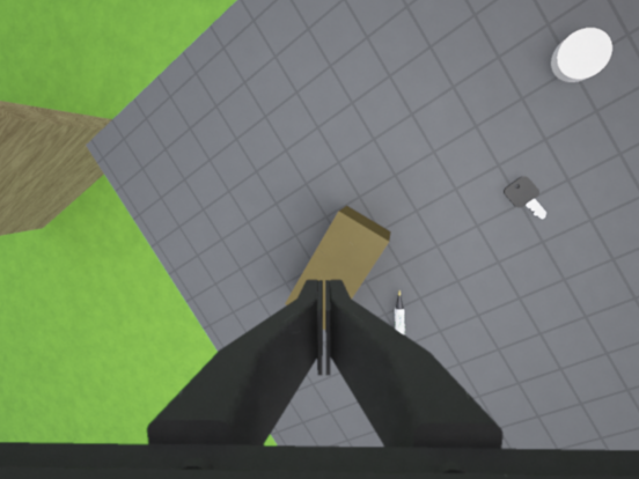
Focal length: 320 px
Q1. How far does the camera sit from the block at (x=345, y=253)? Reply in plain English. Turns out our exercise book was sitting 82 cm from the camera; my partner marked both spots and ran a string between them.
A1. It's about 28.4 cm away.

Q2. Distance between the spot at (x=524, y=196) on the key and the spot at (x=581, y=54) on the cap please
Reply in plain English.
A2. Close to 10.9 cm.

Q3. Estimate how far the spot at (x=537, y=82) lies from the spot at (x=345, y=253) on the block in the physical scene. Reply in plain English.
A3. It comes to 20.9 cm.

